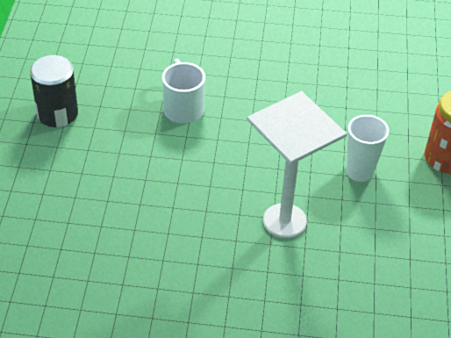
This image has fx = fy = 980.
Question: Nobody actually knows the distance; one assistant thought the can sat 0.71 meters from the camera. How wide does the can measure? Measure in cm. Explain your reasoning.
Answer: Depth ≈ 168.0 cm
Edges: (33, 93), (75, 88)
Span in the image = √((75 - 33)² + (93 - 88)²) = 42 px
True span = depth × span in the image / focal length = 168.0 × 42 / 980 = 7.2 cm
